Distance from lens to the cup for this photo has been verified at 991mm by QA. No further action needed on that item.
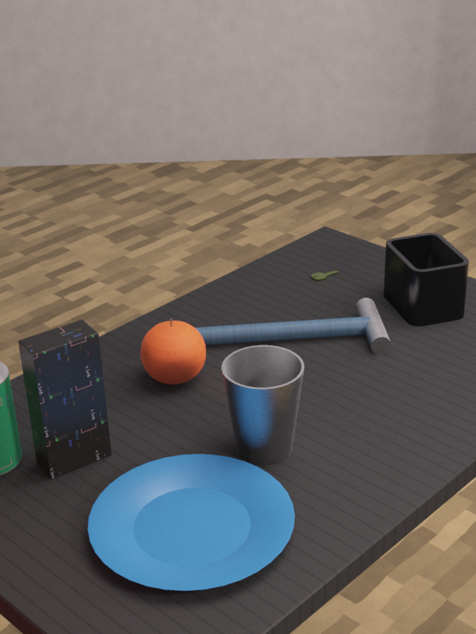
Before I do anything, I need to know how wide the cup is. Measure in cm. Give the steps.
Distance from the camera ≈ 99.1 cm (from the question)
Edges: (227, 399), (298, 410)
Apparent span = √((298 − 227)² + (410 − 399)²) = 72 px
Focal length ≈ 1030 px
Physical span = distance from the camera × apparent span ÷ focal length = 99.1 × 72 ÷ 1030 = 6.9 cm
